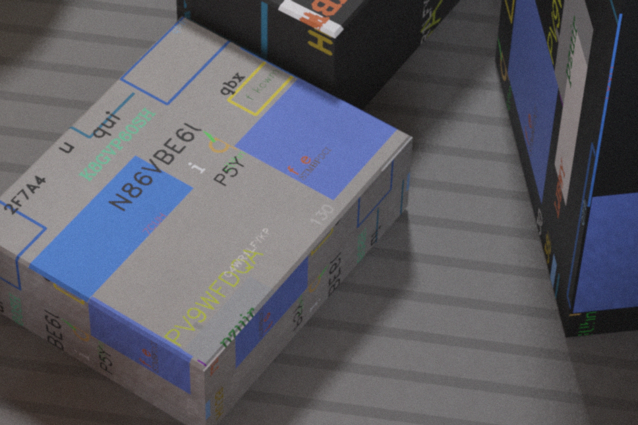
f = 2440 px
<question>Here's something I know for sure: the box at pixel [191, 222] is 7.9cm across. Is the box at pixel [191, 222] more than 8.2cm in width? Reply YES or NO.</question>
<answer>NO.</answer>
